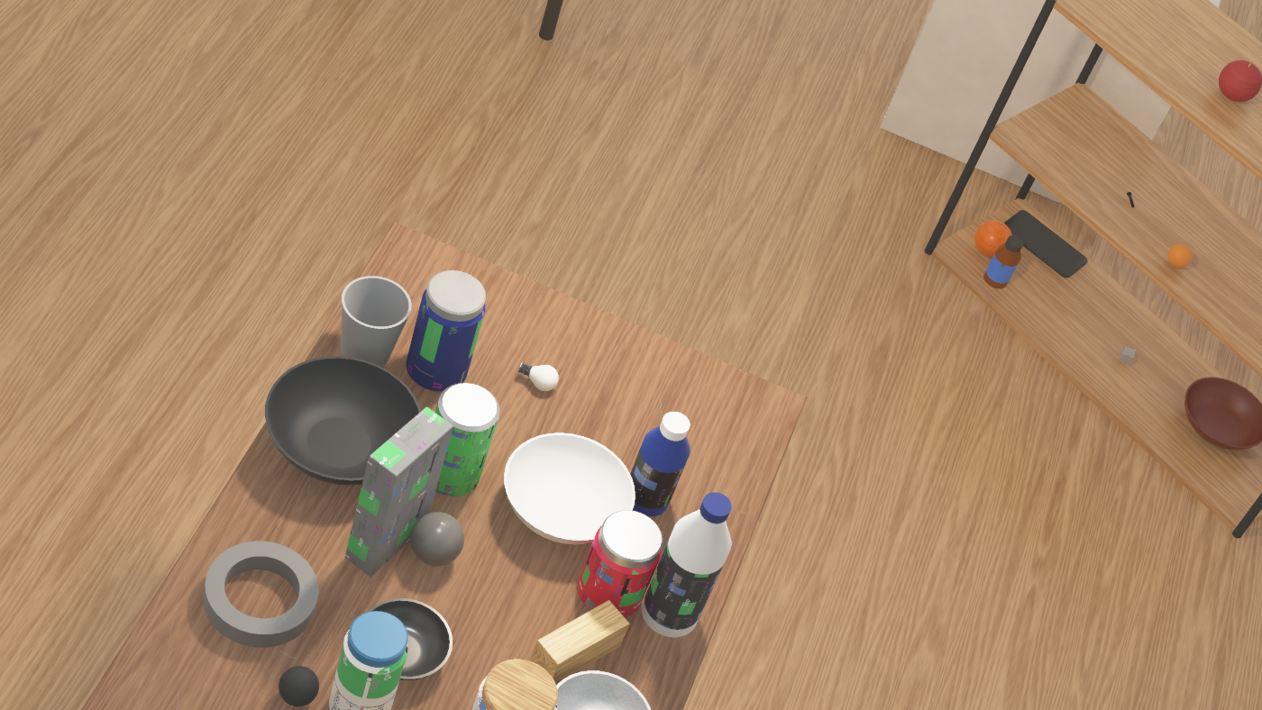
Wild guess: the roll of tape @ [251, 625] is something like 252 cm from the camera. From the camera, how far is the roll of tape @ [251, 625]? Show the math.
Physical size ≈ 11.3 cm
Edge pixels: (205, 583), (315, 605)
Apparent size = sqrt((315 - 205)^2 + (605 - 583)^2) = 112 px
Focal length ≈ 2210 px
Distance from the camera = focal length * physical size / apparent size = 2210 * 11.3 / 112 = 223.0 cm
